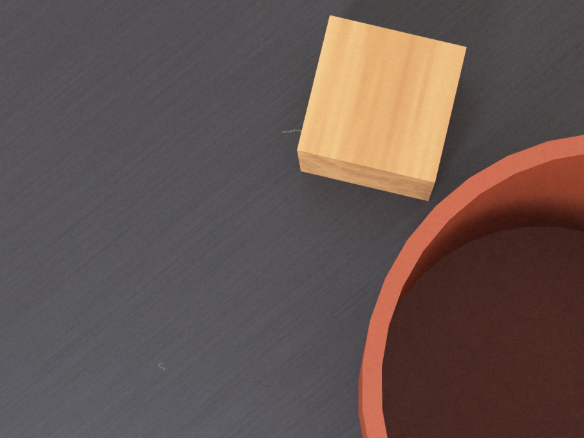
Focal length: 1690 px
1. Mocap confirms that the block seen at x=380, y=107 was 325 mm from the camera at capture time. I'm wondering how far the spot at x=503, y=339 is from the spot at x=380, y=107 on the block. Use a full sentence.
In the real scene, the spot at x=380, y=107 on the block and the spot at x=503, y=339 are separated by 56 mm, point to point.
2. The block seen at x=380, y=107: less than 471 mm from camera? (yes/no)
yes
